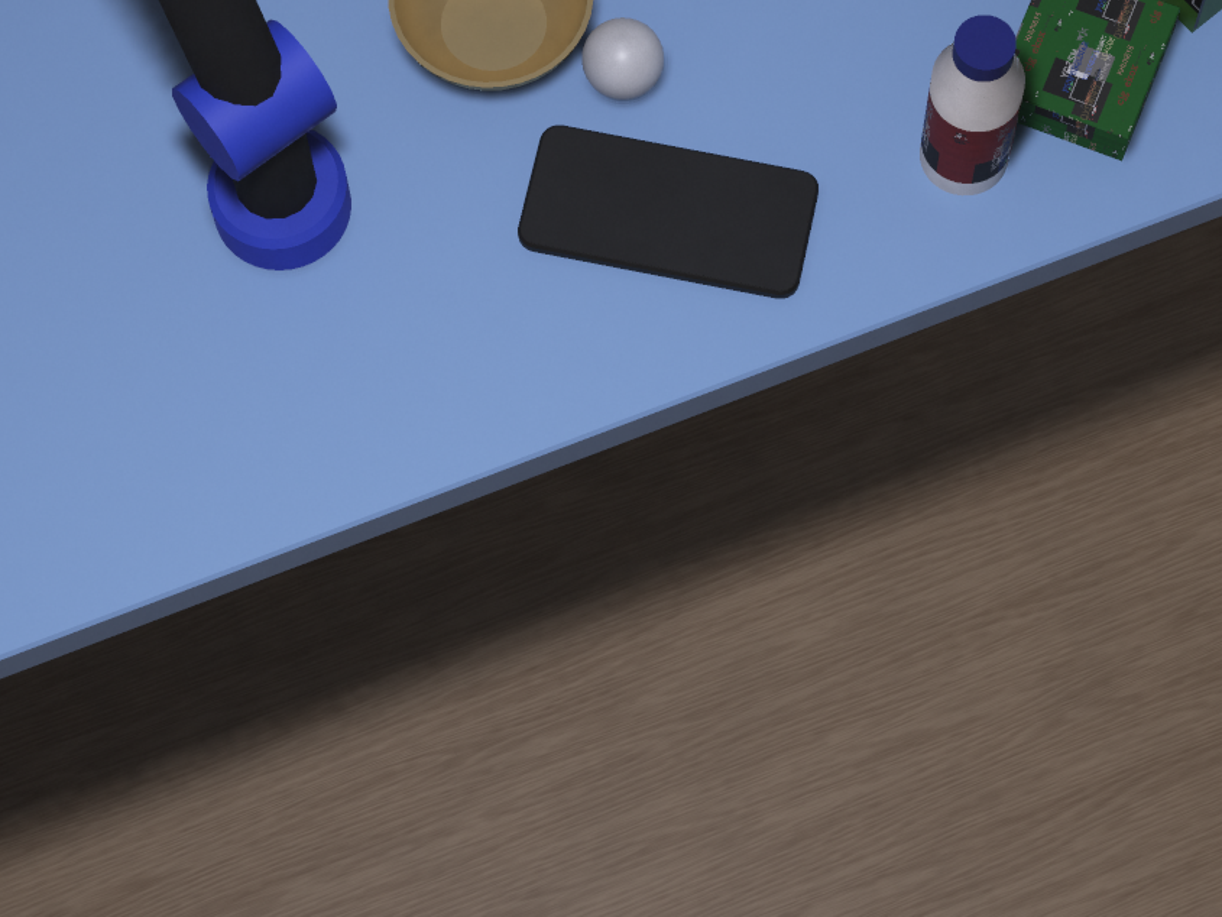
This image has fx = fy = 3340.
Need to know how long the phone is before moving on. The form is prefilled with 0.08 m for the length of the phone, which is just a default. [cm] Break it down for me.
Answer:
Depth ≈ 171.2 cm
Endpoints: (529, 184), (809, 238)
Size in the image = √((809 - 529)² + (238 - 184)²) = 285 px
Actual size = depth · size in the image / focal length = 171.2 · 285 / 3340 = 14.6 cm
